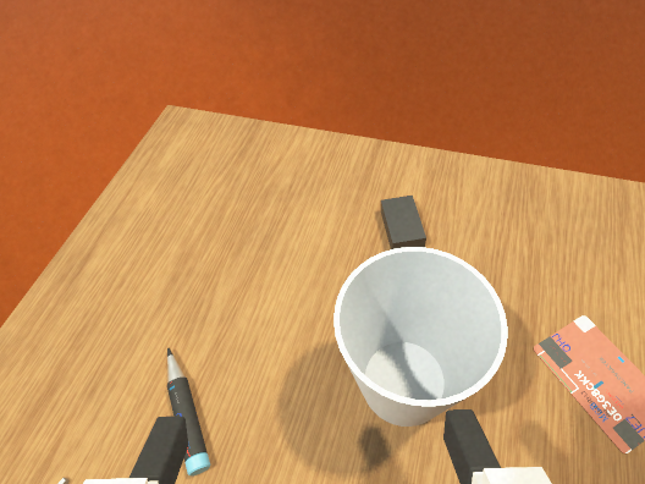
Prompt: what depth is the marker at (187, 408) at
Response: It's roughly 0.32 metres from the lens.

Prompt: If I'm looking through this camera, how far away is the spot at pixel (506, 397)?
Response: I'd estimate 0.32 metres.

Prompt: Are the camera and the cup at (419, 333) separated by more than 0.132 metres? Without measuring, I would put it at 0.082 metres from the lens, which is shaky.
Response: yep

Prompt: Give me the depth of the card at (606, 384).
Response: The camera is 0.318 metres from the card at (606, 384).

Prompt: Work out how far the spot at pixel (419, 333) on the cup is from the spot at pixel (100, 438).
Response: ~0.245 metres

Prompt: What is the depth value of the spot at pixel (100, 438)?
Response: I'd estimate 0.328 metres.

